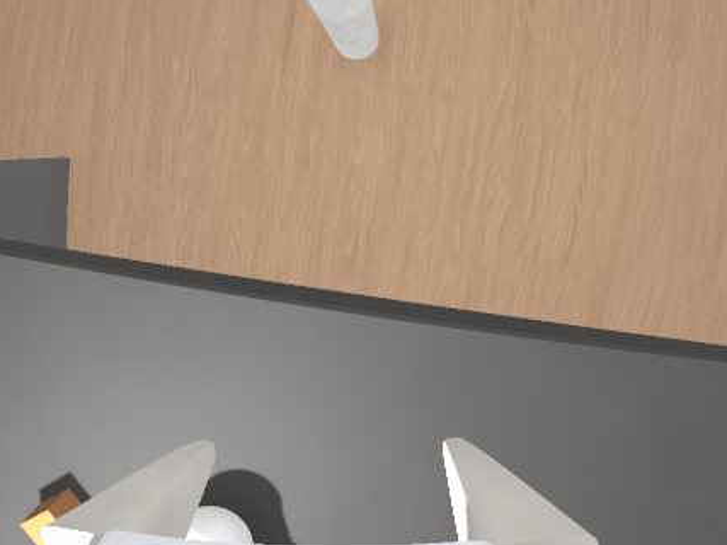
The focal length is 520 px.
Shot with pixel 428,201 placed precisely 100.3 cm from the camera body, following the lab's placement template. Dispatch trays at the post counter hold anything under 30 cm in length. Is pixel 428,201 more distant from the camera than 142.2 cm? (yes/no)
no
